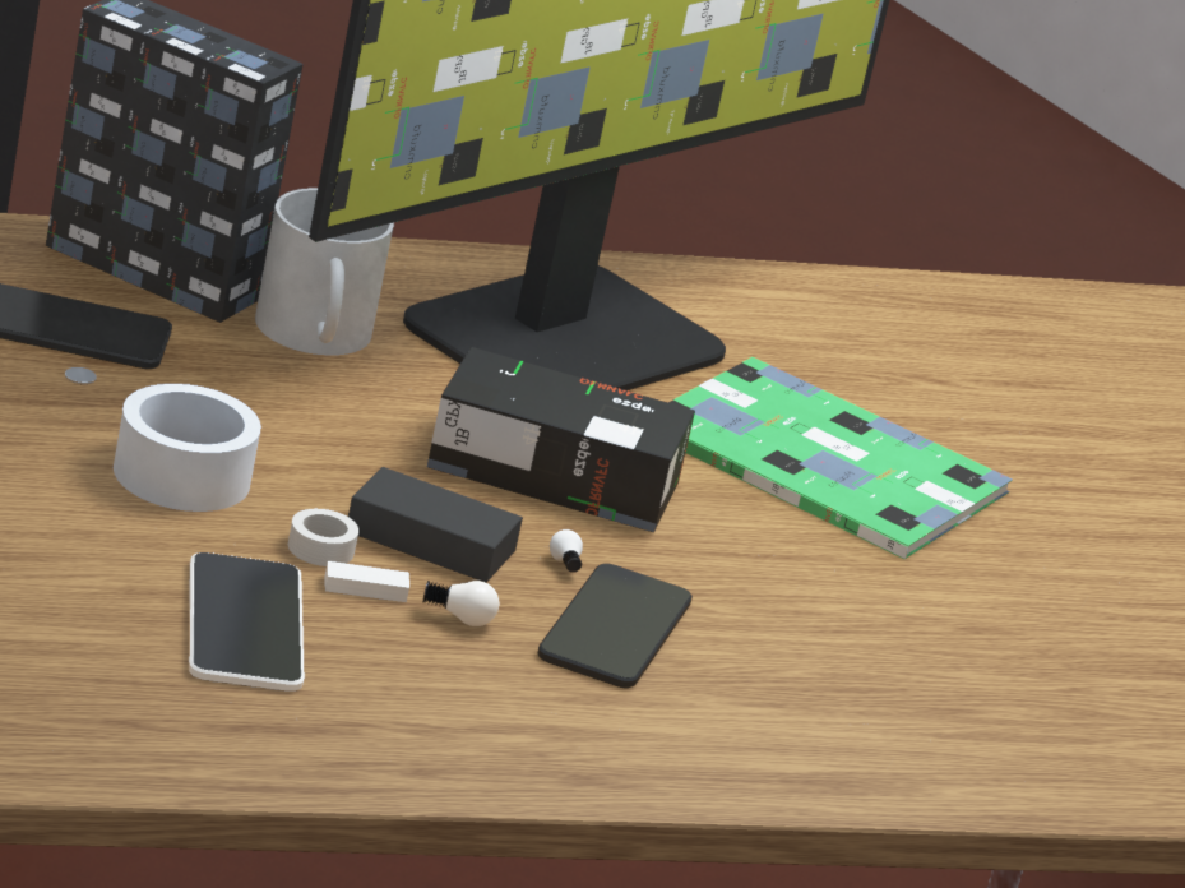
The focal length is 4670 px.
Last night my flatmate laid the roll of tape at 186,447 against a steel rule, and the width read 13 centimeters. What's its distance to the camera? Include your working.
Physical span ≈ 13.0 cm (your figure)
Edge pixels: (119, 435), (254, 459)
Span in the image = √((254 − 119)² + (459 − 435)²) = 137 px
Depth = focal length × physical span / span in the image = 4670 × 13.0 / 137 = 443.1 cm
